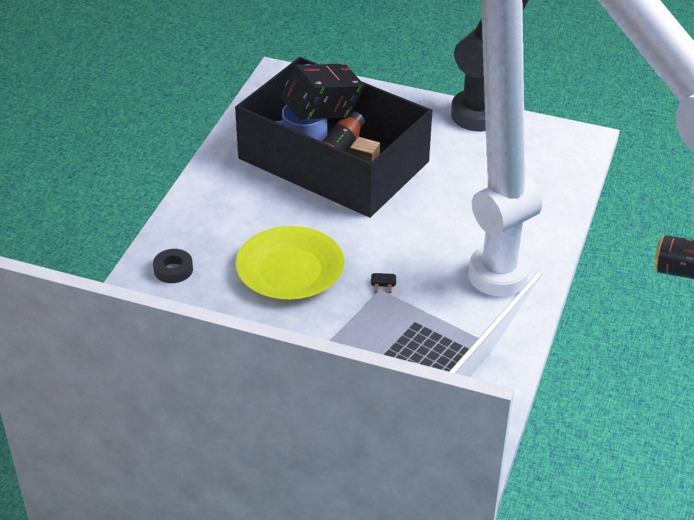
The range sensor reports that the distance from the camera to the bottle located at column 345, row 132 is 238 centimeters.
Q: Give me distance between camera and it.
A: 238 centimeters
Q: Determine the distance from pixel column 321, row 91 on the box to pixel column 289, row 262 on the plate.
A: 32 centimeters
